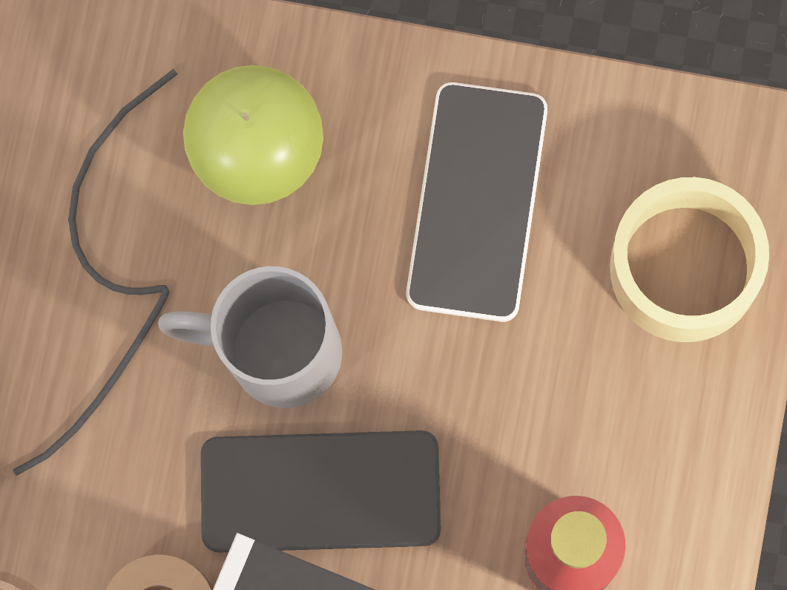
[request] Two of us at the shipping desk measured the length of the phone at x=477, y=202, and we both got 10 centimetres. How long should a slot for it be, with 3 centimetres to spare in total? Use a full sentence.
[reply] It works out to 13 centimetres.
